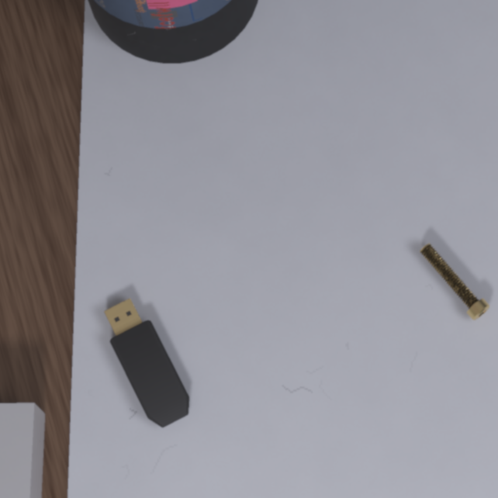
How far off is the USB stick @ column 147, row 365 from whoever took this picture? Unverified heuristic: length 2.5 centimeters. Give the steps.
True size ≈ 5.4 cm
Opposite edges: (117, 305), (174, 420)
Size in the image = √((174 − 117)² + (420 − 305)²) = 128 px
Focal length ≈ 1750 px
Depth = focal length × true size / size in the image = 1750 × 5.4 / 128 = 73.8 cm
